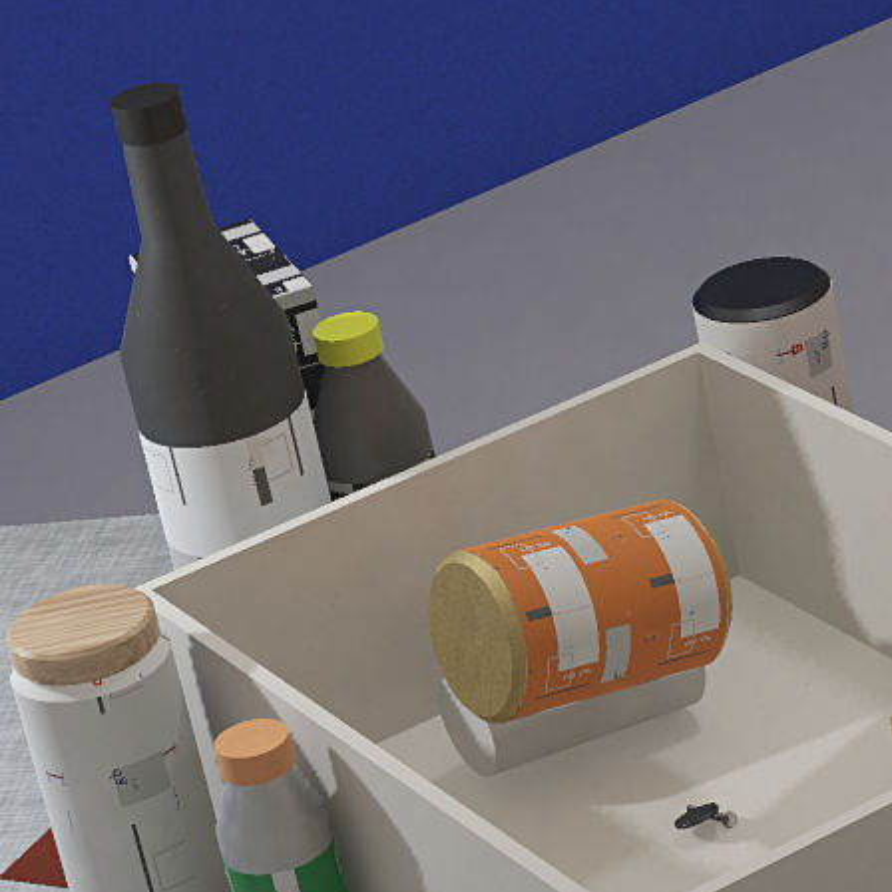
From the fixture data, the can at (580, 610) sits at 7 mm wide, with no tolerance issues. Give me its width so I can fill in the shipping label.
About 7 centimeters, going by the photo. Is 7 mm a typo?
